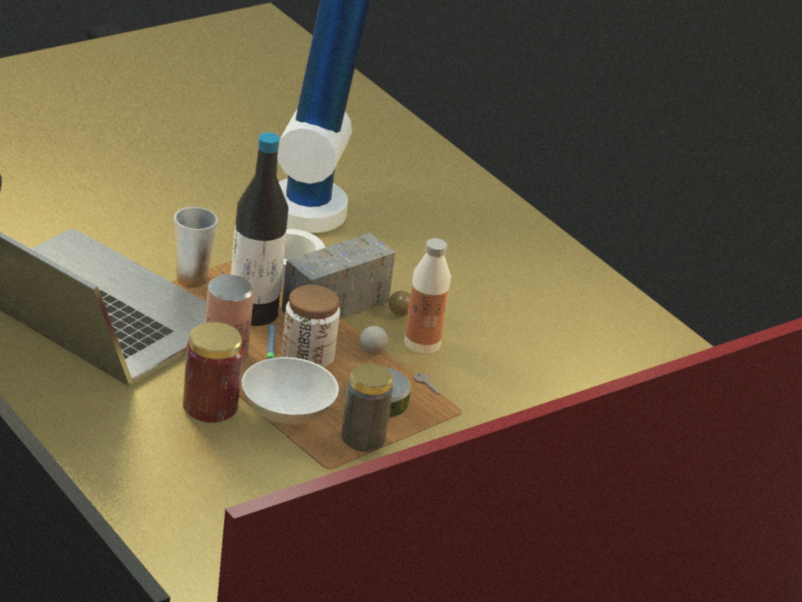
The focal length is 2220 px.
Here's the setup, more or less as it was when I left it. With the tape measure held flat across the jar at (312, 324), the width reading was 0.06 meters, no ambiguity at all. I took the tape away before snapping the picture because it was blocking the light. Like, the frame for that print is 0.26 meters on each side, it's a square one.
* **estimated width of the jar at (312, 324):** 0.06 meters.
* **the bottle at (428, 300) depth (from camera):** 2.52 meters.
